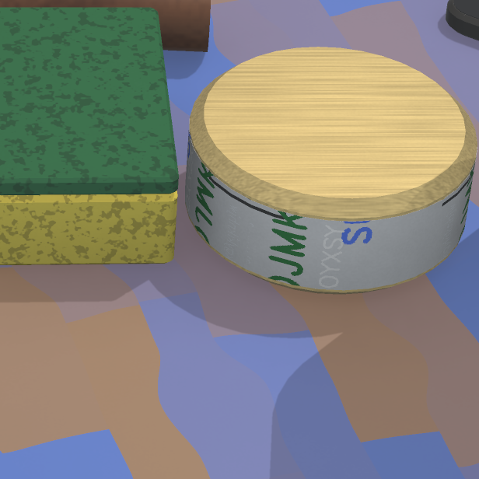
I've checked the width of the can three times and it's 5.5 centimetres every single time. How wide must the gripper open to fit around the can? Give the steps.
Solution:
Actual size = 5.5 cm (your figure)
There's nothing to calculate: the width is 5.5 cm.
